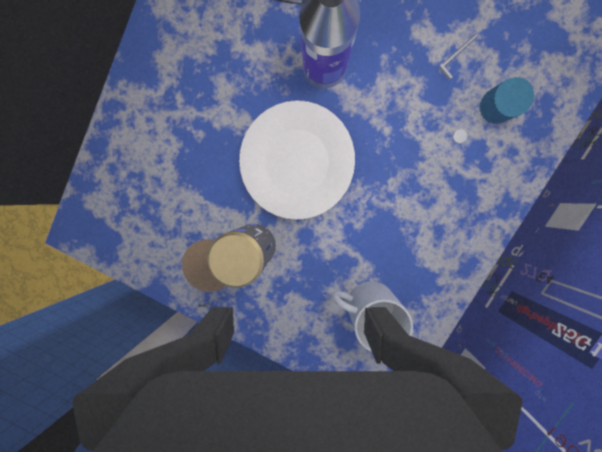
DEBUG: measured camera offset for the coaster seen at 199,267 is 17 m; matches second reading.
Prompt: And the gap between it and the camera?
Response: Roughly 16.7 inches. The 17 m figure must have the wrong number or unit.

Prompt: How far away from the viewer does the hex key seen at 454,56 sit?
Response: about 14.4 inches

